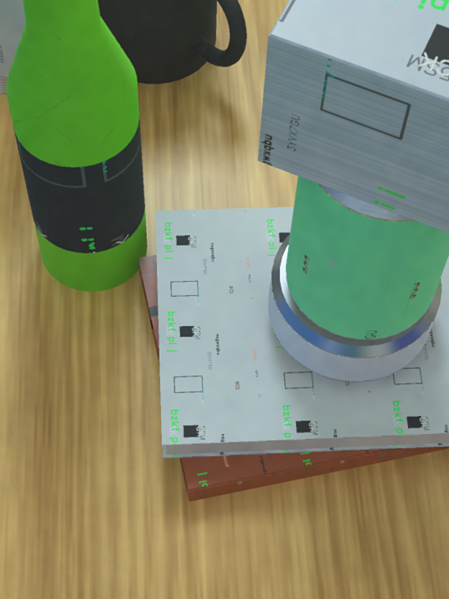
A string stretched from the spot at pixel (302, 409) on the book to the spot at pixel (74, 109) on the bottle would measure 7in.
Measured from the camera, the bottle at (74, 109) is 20in away.
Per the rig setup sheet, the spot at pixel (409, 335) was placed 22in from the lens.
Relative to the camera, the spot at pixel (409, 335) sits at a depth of 22in.
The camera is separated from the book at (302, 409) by 23in.
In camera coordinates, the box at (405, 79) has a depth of 16in.
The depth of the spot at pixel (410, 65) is 16in.
